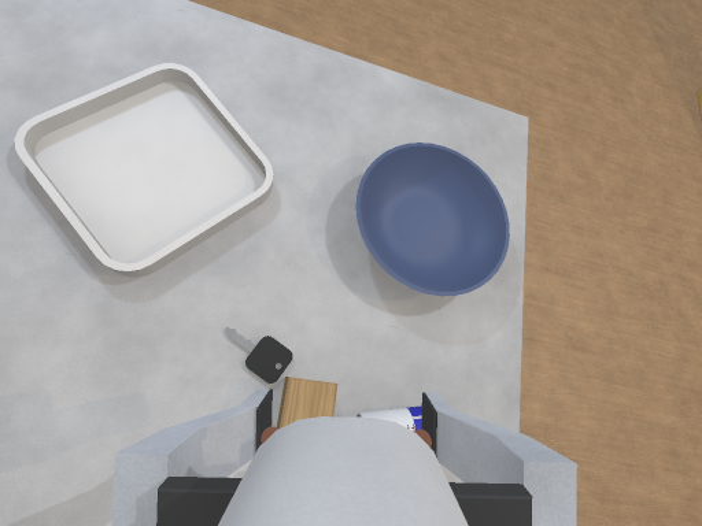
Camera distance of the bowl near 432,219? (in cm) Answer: 30.1
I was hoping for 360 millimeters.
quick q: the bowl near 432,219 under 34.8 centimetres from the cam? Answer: yes
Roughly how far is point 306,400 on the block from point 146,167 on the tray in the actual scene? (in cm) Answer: 19.1
